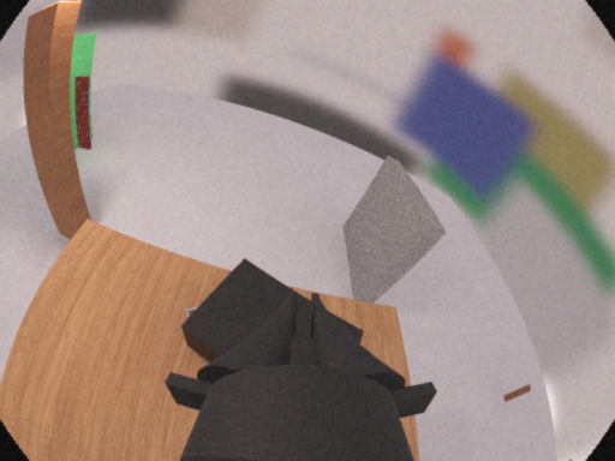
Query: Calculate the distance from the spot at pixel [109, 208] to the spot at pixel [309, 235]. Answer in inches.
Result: 65.4
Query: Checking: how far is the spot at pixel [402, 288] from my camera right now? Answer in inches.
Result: 73
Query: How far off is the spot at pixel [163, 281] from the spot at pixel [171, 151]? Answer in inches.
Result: 88
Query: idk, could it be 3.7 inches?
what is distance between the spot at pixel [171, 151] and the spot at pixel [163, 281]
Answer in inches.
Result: 88
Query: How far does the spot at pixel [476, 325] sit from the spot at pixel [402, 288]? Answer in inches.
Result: 46.1
